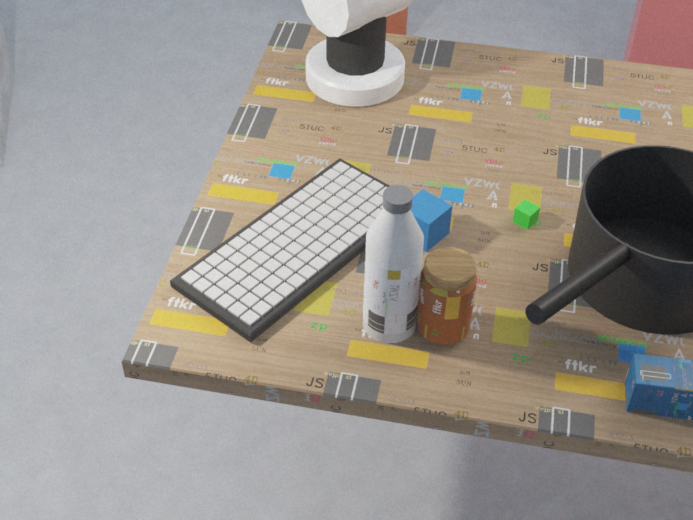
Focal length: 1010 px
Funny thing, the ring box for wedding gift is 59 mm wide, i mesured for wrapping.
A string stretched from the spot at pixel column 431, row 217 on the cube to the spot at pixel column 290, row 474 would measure 712 mm.
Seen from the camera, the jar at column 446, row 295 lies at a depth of 1060 mm.
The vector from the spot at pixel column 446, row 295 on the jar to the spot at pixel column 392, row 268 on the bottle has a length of 67 mm.
